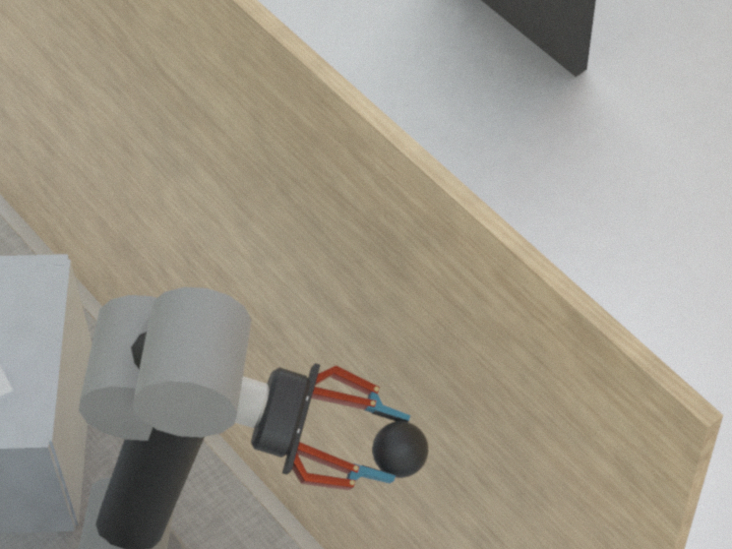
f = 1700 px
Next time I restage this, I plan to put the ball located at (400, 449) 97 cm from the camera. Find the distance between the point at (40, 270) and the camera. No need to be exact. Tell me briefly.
Close to 201 cm.
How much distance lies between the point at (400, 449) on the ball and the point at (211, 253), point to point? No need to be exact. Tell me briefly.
73 cm
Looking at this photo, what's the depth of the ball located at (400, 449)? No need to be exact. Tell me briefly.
167 cm, roughly.
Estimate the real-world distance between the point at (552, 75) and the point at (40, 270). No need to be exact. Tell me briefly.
Around 151 cm, point to point.
